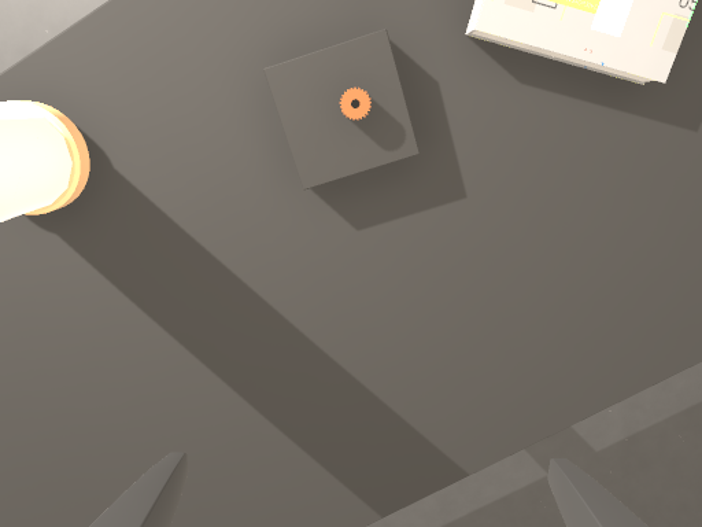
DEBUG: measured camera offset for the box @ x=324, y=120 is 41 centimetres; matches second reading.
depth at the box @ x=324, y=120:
41 centimetres
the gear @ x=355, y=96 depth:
38.8 centimetres
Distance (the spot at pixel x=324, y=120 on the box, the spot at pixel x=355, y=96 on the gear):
3.4 centimetres
